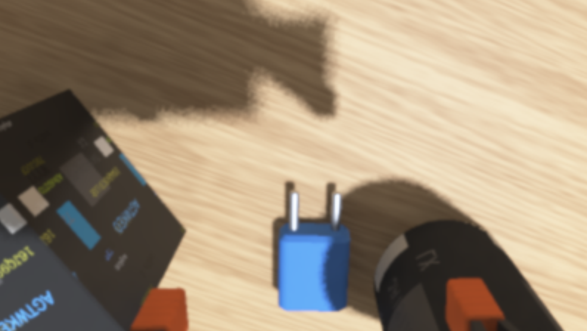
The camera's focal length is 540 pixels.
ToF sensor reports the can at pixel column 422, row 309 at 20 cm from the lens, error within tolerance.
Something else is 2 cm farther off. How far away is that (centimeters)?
It works out to 22 cm.
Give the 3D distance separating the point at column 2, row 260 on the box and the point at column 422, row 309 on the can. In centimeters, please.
Measured point to point, the point at column 2, row 260 on the box and the point at column 422, row 309 on the can are 14.2 cm apart.
